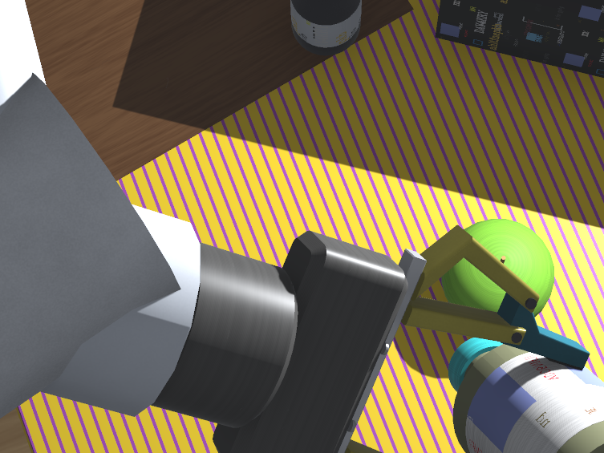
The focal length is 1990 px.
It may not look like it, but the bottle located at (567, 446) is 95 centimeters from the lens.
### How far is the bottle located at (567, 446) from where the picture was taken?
95 centimeters

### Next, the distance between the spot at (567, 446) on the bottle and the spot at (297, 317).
14.3 centimeters

